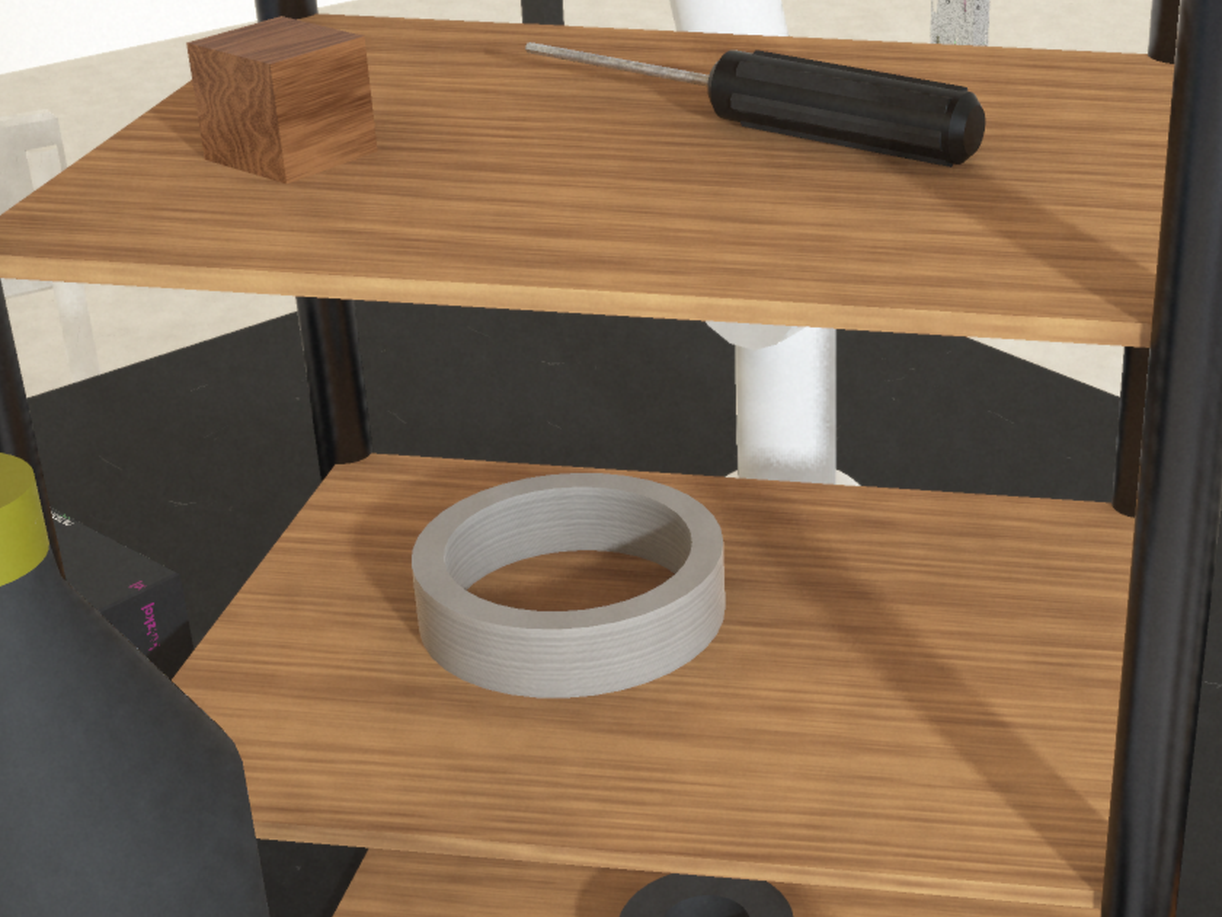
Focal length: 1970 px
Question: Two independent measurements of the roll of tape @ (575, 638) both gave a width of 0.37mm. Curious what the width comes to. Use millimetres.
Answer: Roughly 91mm. The 0.37mm figure must have the wrong number or unit.

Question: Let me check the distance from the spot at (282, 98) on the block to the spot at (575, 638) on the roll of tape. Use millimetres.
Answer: The distance is about 173mm.

